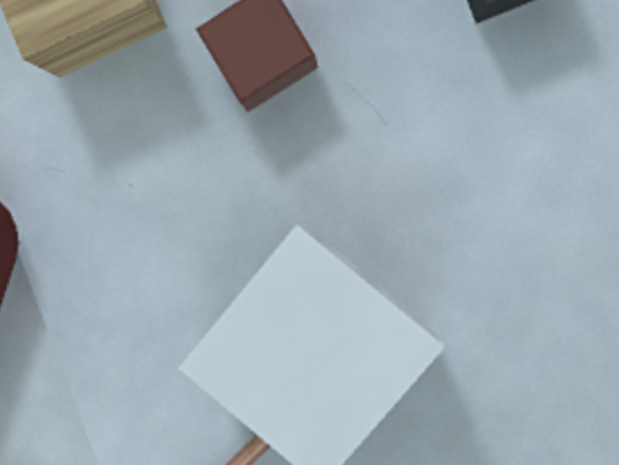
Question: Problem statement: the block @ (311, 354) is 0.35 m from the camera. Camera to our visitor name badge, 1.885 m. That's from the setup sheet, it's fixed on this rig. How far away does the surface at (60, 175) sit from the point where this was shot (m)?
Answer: about 0.417 m

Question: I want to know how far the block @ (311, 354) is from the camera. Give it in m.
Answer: 0.35 m

